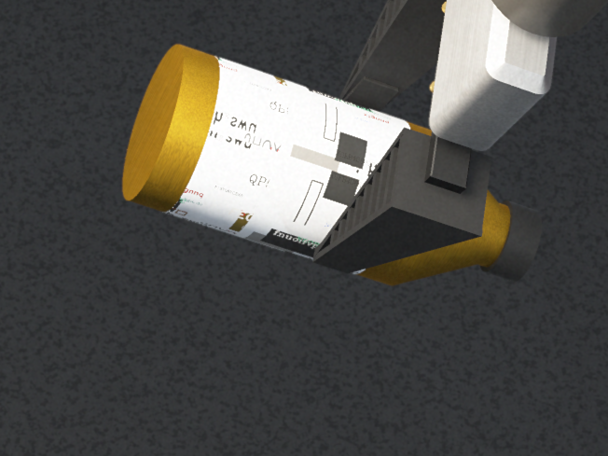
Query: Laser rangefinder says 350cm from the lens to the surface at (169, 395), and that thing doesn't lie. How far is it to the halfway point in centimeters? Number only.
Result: 175
